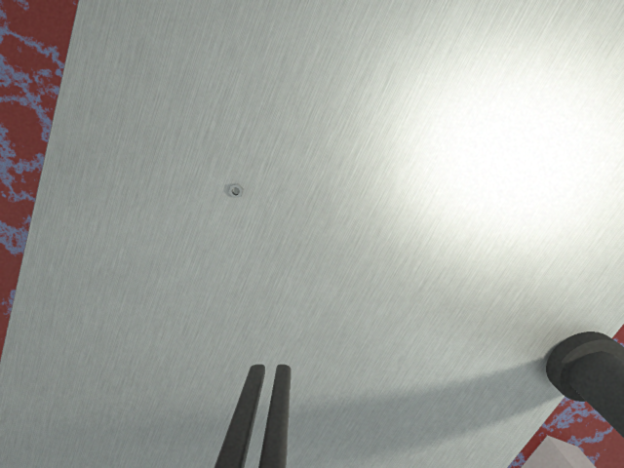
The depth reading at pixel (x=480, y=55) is 0.32 m.
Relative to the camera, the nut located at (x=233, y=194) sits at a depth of 0.34 m.
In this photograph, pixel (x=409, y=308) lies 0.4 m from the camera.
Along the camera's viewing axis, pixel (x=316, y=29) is 0.31 m out.
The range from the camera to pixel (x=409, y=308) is 0.4 m.
